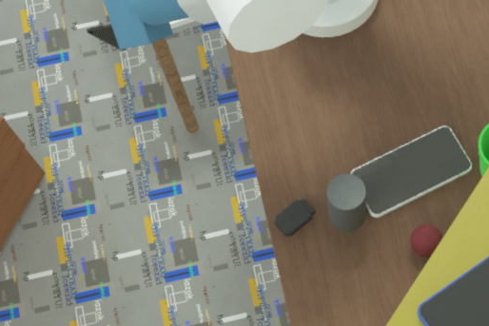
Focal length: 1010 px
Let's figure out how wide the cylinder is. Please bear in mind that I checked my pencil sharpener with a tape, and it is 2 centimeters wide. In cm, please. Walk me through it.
Distance from the camera ≈ 115.0 cm
Opposite edges: (328, 202), (365, 202)
Size in pixels = 365 − 328 = 37 px
True size = distance from the camera × size in pixels / focal length = 115.0 × 37 / 1010 = 4.2 cm
